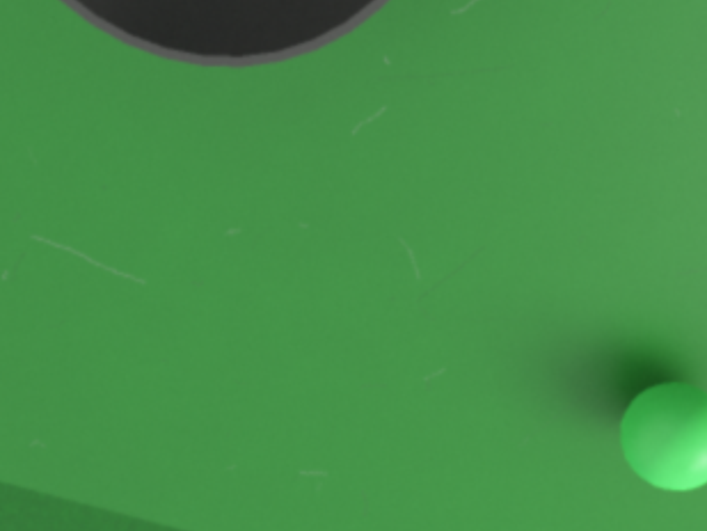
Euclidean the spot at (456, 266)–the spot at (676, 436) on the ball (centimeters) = 10
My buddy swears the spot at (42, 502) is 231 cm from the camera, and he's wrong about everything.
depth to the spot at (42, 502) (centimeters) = 156
